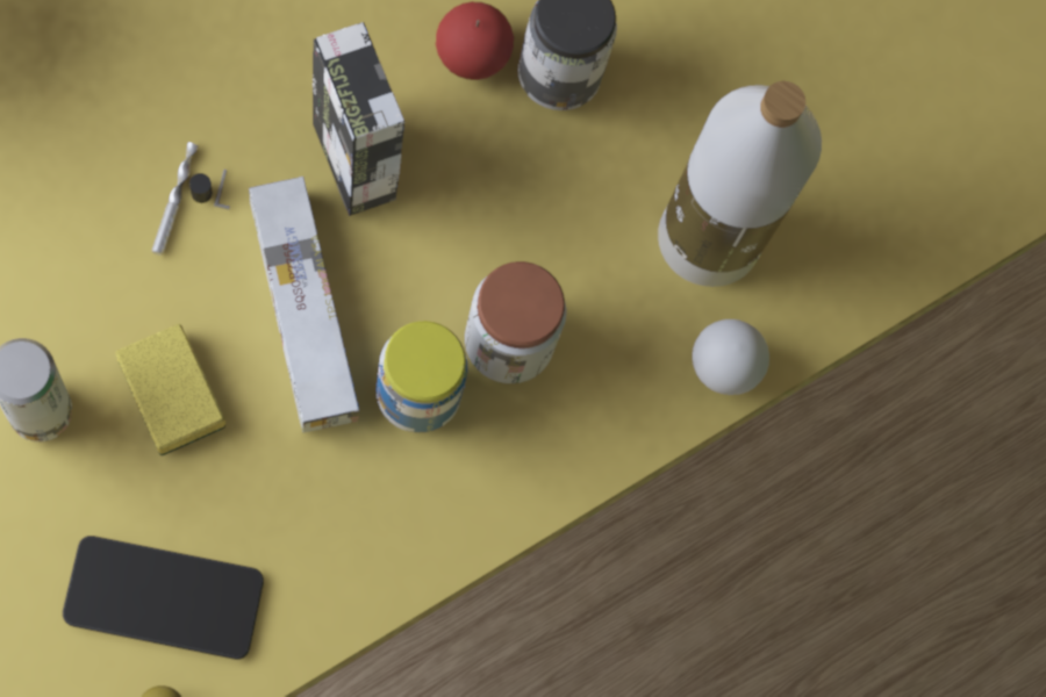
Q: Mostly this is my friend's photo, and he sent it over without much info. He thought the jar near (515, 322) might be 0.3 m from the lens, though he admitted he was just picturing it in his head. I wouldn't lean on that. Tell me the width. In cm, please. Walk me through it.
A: Distance from the camera: about 170.6 cm
Edge pixels: (471, 307), (558, 336)
Size in pixels = sqrt((558 - 471)^2 + (336 - 307)^2) = 92 px
Focal length: about 2170 px
Actual size = distance from the camera * size in pixels / focal length = 170.6 * 92 / 2170 = 7.2 cm
